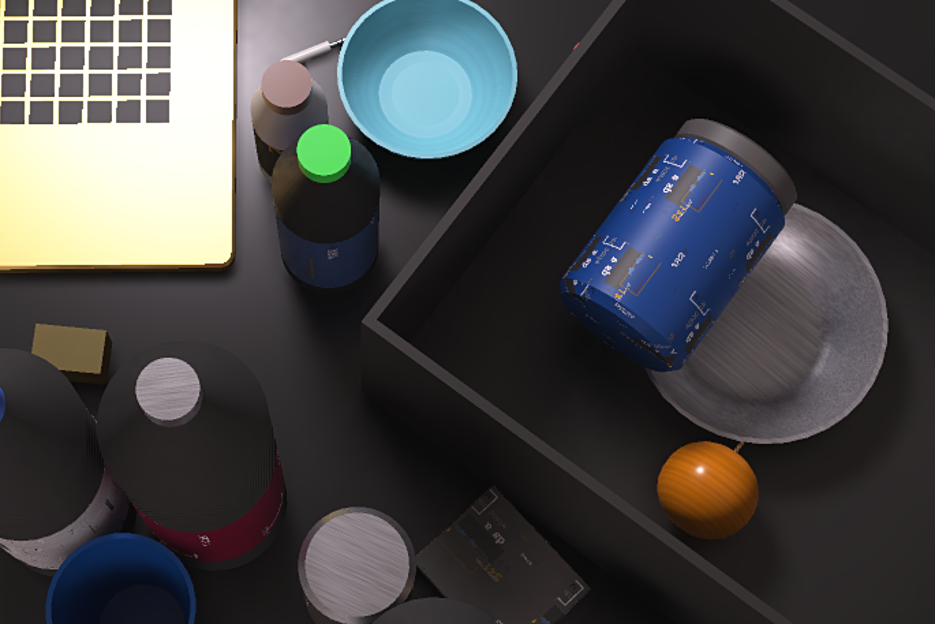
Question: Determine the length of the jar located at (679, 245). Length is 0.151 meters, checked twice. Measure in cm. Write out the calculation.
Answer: Physical span ≈ 15.1 cm (given)
There's nothing to calculate: the length is 15.1 cm.
